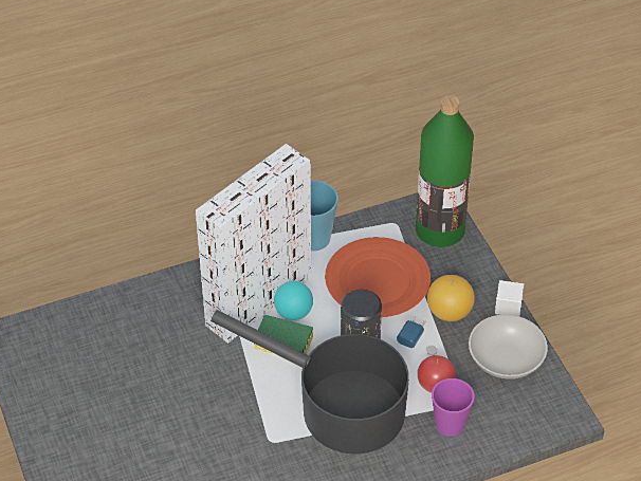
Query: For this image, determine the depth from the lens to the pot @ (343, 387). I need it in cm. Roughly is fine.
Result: 271 cm.
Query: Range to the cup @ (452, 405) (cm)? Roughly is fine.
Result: 266 cm.
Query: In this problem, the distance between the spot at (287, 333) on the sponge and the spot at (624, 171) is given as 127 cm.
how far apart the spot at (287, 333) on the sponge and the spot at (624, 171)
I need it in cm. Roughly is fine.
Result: 127 cm.
